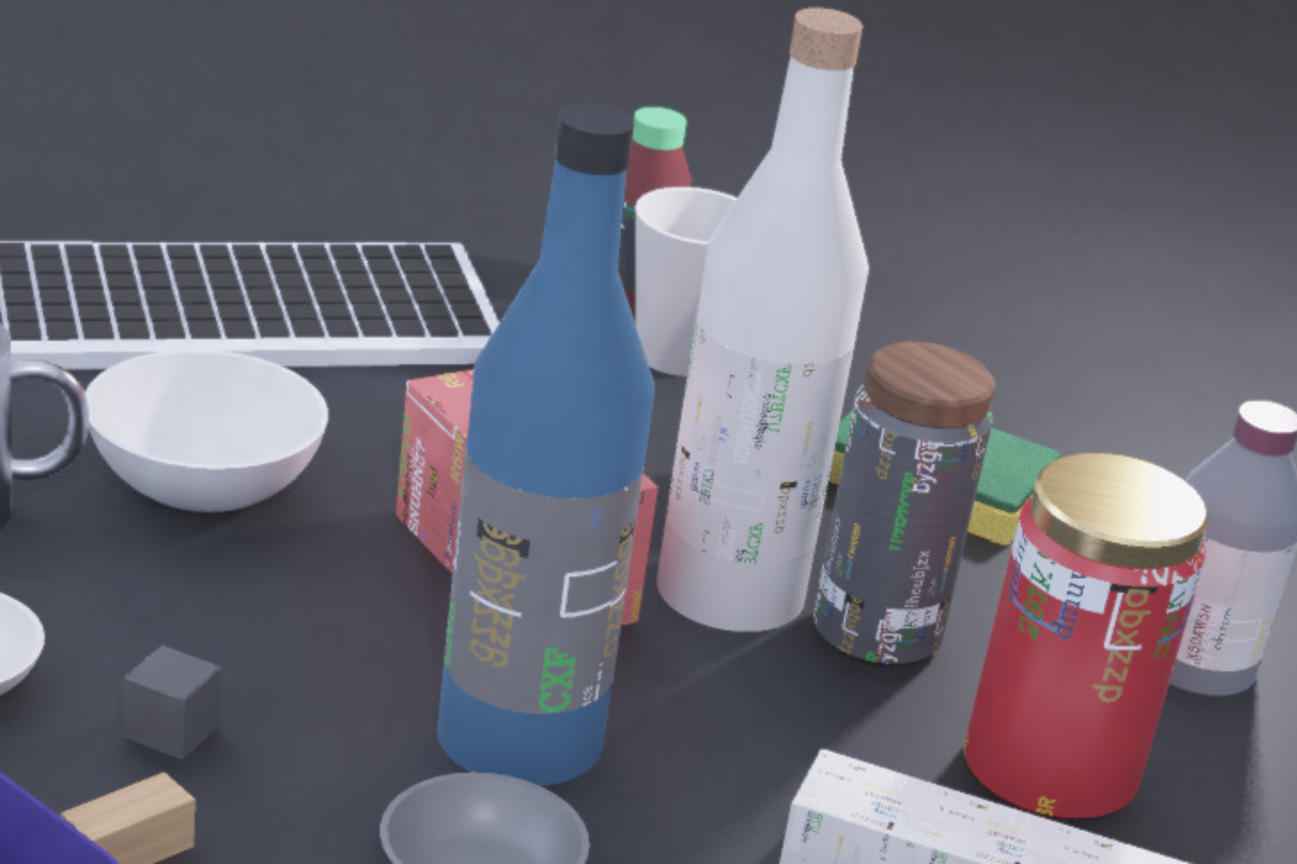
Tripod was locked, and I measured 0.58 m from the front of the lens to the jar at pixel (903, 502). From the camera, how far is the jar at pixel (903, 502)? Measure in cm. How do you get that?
Distance from the camera = 58.0 cm (given)
Answer: 58.0 cm
